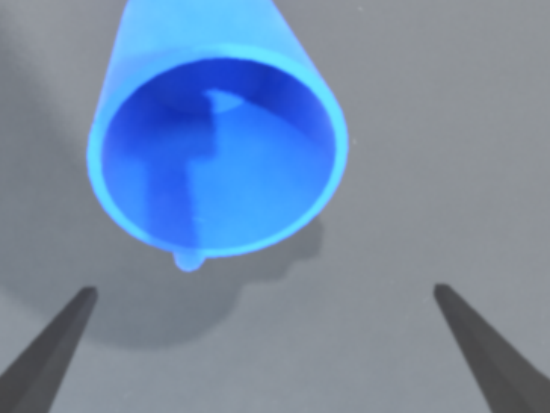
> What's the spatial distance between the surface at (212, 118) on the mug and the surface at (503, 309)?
33.1 centimetres
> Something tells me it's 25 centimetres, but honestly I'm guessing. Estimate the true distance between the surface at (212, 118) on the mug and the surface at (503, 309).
33.1 centimetres
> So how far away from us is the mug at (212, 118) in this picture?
19.5 centimetres
